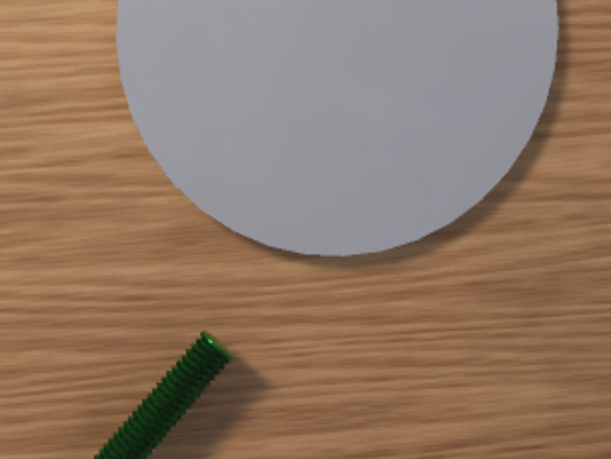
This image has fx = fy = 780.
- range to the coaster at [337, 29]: 18.4 cm
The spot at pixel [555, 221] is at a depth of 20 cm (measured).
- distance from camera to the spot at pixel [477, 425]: 20.1 cm
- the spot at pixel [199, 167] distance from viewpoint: 17.6 cm
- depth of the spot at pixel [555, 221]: 20 cm
